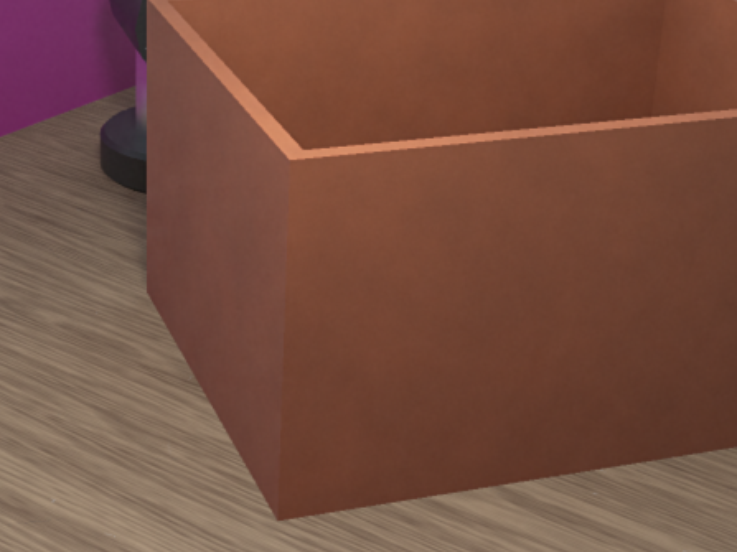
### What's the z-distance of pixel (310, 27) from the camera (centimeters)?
116.5

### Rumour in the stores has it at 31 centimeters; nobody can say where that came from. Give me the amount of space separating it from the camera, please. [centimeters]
116.5

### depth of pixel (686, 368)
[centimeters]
103

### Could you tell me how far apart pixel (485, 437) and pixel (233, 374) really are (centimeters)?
15.4

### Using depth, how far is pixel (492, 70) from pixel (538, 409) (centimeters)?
32.1

